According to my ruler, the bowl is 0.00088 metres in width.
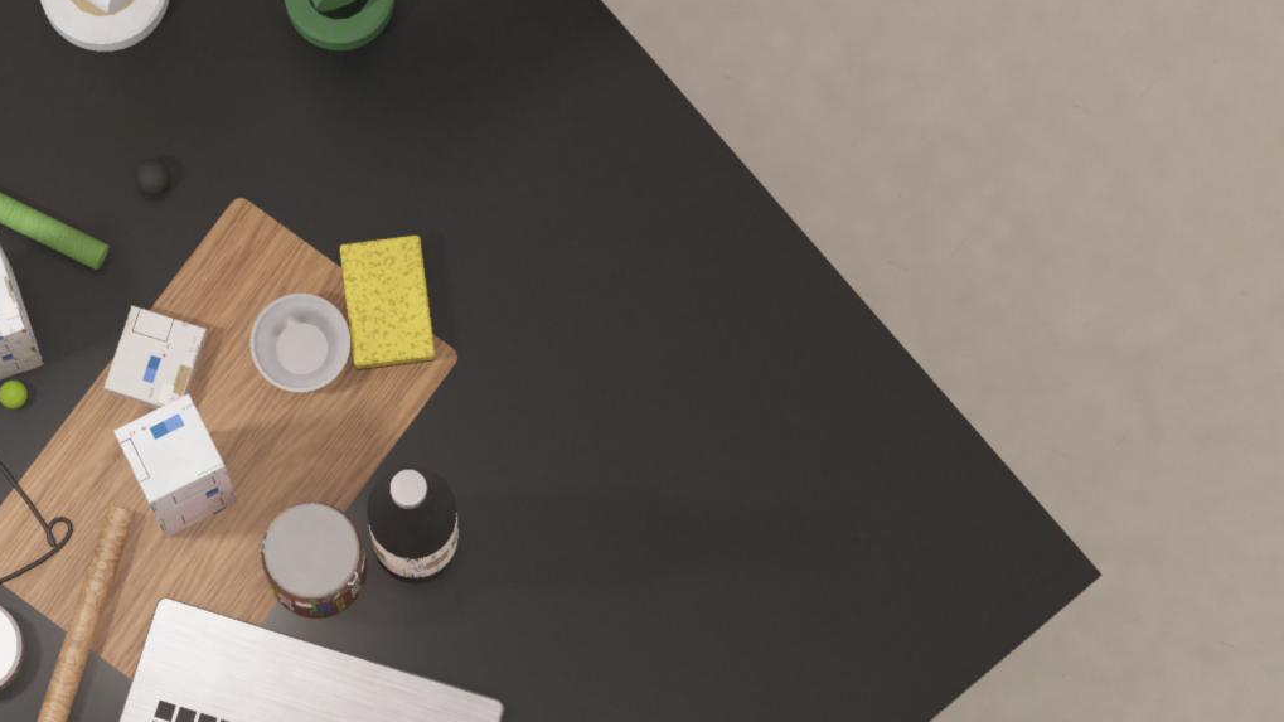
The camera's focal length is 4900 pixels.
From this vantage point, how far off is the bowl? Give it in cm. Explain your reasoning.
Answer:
0.00088 metres can't be right, so I'll go by the picture.
Actual size: about 8.8 cm
Edge pixels: (251, 342), (349, 342)
Size in the image = 349 - 251 = 98 px
Distance from the camera = focal length * actual size / size in the image = 4900 * 8.8 / 98 = 440.0 cm
